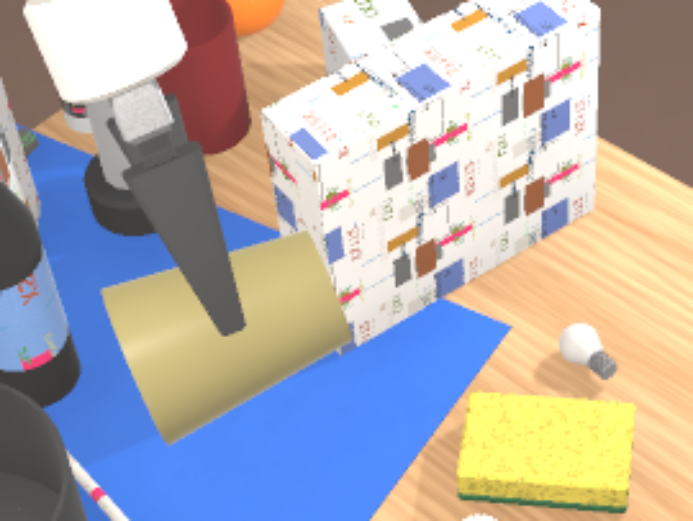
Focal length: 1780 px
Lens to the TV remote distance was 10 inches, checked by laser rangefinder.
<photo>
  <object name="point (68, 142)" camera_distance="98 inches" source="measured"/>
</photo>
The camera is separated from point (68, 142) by 98 inches.
